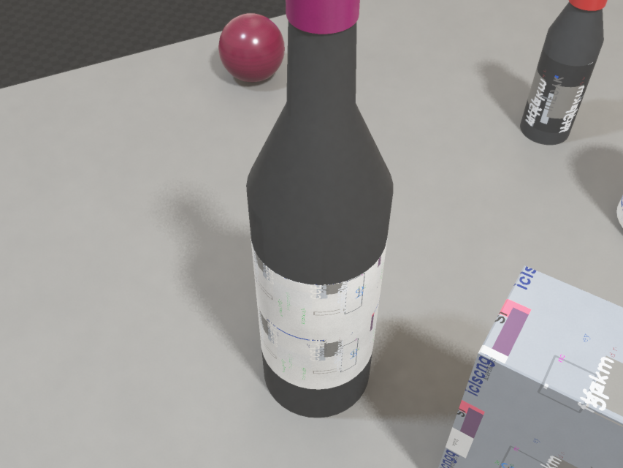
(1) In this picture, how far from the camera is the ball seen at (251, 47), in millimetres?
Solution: approximately 670 millimeters
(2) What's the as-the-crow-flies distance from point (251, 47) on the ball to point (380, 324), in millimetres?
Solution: approximately 310 millimeters
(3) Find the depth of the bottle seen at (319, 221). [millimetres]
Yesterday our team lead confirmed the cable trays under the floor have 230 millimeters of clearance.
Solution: approximately 328 millimeters
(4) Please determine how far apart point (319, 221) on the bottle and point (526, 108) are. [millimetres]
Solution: approximately 396 millimeters
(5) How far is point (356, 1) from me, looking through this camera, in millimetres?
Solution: approximately 271 millimeters
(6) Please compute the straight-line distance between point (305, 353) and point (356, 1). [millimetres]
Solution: approximately 215 millimeters
